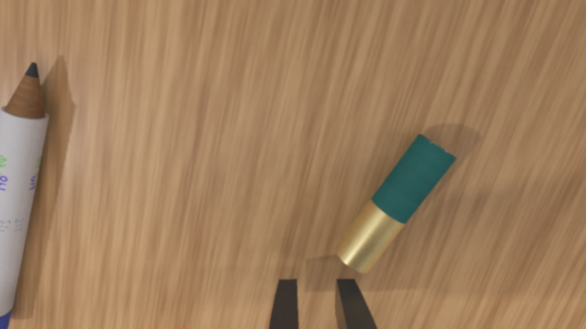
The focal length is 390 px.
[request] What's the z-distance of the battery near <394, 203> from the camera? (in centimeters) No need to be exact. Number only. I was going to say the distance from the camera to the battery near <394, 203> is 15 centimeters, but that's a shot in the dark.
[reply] 13
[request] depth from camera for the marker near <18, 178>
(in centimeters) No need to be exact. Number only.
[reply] 12
